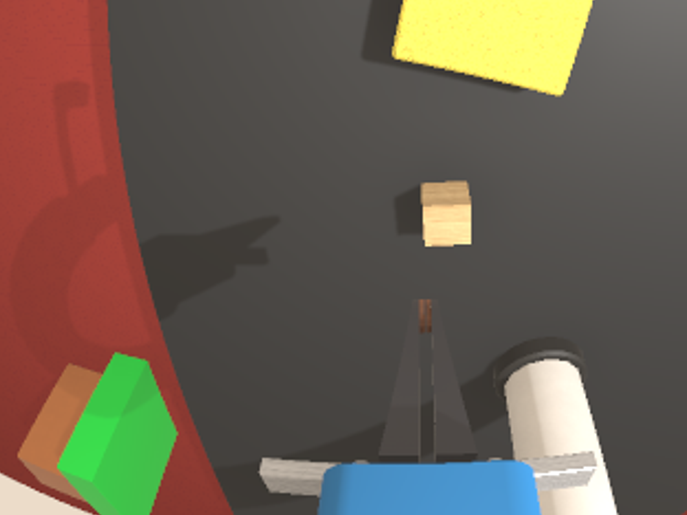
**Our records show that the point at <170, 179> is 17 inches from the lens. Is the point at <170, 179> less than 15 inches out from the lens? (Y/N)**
N

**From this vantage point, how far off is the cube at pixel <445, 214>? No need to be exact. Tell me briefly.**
15 inches from the camera.

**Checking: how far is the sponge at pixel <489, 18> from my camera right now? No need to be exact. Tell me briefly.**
It's 11 inches away.

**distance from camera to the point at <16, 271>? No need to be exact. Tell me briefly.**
The camera is 84 inches from the point at <16, 271>.

